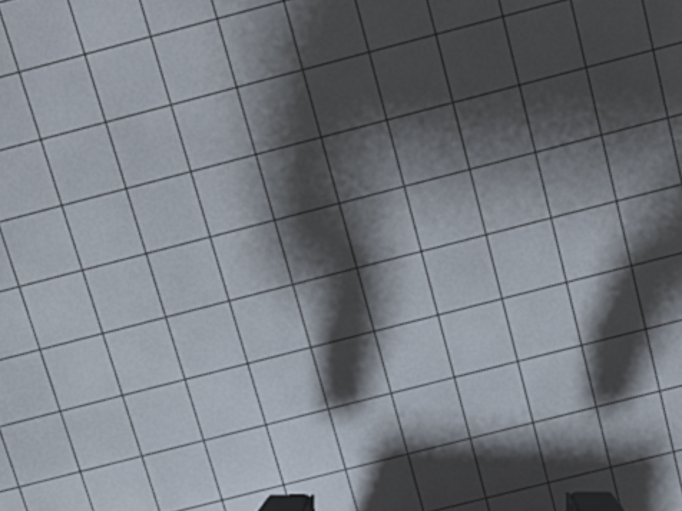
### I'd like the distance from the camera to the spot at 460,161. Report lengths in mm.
181 mm

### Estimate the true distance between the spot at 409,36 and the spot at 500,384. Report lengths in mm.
88 mm

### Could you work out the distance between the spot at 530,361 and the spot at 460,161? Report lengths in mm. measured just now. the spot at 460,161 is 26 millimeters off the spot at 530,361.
26 mm

